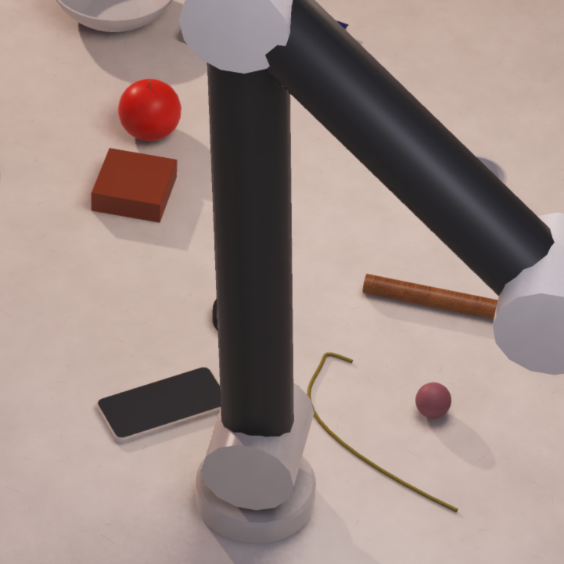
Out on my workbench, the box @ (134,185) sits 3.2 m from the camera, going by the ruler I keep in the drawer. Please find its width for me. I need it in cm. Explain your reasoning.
Depth = 320.0 cm (given)
Edge pixels: (97, 178), (170, 191)
Apparent span = sqrt((170 - 97)**2 + (191 - 178)**2) = 74 px
Focal length ~ 2510 px
Real span = depth * apparent span / focal length = 320.0 * 74 / 2510 = 9.4 cm
